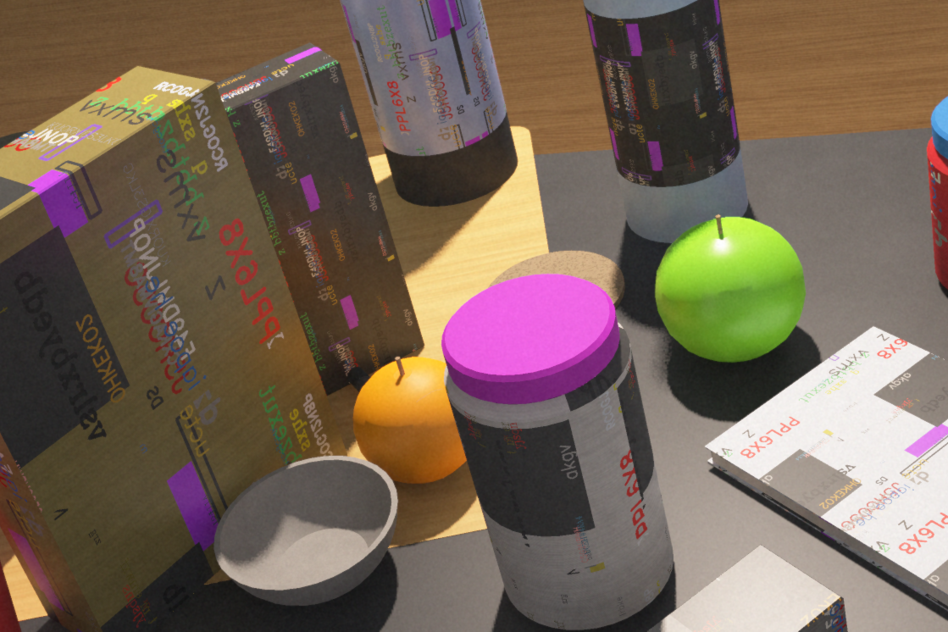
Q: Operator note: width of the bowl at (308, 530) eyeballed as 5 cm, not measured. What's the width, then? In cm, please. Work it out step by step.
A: Depth: about 70.6 cm
Edge pixels: (226, 573), (395, 489)
Apparent size = sqrt((395 - 226)^2 + (573 - 489)^2) = 189 px
Focal length: about 1480 px
Physical size = depth * apparent size / focal length = 70.6 * 189 / 1480 = 9.0 cm
